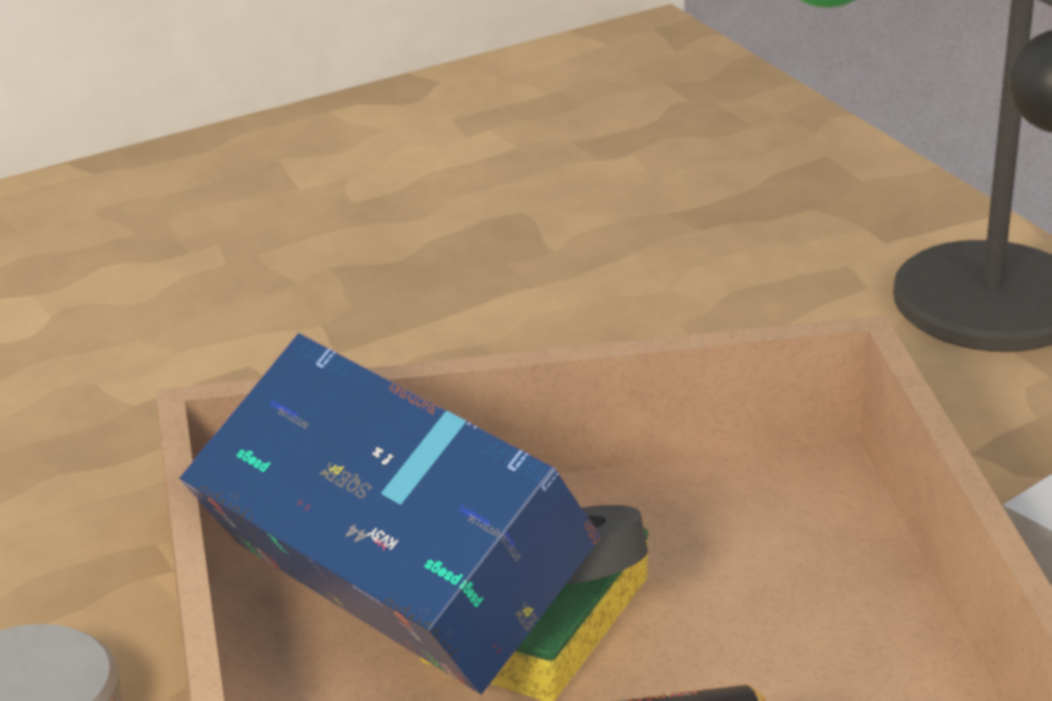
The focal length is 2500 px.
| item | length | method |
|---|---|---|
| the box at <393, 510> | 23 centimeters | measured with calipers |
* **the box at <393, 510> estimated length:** 23 centimeters
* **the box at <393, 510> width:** 13.4 centimeters
